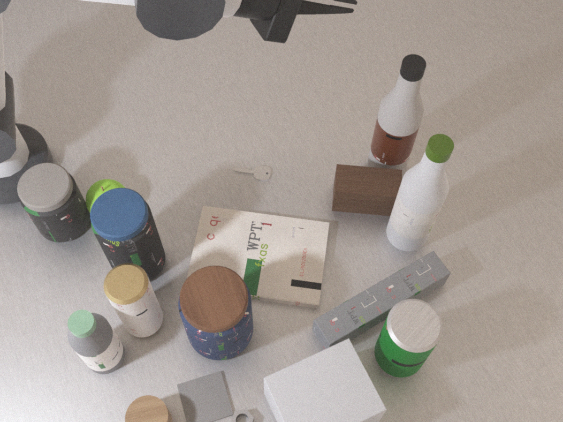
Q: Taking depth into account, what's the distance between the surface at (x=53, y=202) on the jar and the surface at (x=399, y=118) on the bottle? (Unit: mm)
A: around 466 mm
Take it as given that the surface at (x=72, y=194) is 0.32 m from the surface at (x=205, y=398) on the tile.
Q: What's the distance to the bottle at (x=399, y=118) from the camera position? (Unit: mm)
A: around 910 mm
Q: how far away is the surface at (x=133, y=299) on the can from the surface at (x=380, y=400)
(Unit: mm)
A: around 310 mm
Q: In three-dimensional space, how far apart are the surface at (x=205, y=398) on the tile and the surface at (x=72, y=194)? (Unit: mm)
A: 320 mm
